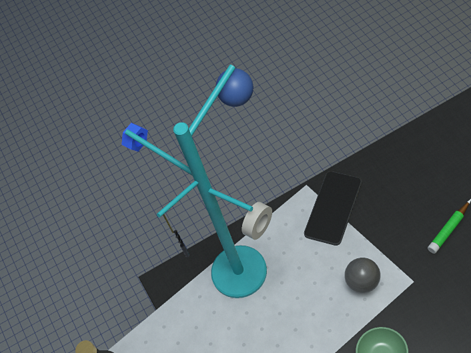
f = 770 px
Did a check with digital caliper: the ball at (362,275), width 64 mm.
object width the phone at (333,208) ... 74 mm
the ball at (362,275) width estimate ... 64 mm
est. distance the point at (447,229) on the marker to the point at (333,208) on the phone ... 226 mm
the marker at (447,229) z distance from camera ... 1470 mm
